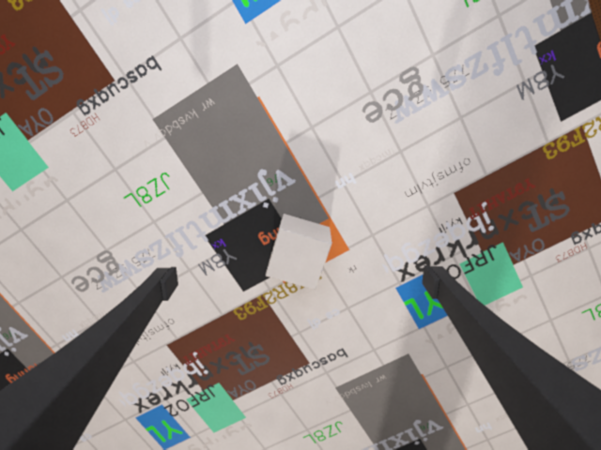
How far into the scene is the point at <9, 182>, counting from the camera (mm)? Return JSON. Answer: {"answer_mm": 211}
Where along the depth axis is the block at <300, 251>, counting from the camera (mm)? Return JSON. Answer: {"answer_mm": 189}
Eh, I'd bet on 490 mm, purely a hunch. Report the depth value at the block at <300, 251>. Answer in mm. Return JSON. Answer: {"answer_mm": 189}
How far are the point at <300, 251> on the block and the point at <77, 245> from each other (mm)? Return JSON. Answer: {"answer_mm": 134}
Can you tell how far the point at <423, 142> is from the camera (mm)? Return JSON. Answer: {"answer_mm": 197}
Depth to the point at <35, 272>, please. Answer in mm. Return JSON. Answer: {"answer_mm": 227}
